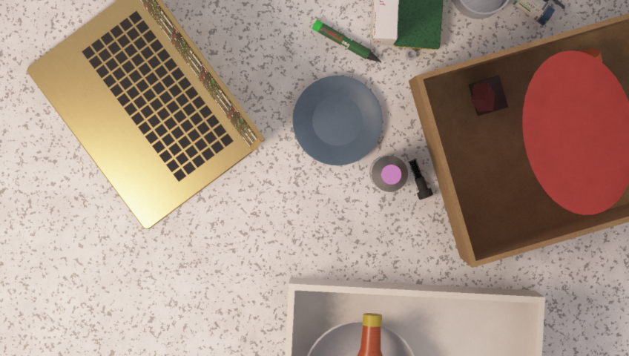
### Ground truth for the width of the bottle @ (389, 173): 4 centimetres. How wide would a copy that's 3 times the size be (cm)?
12

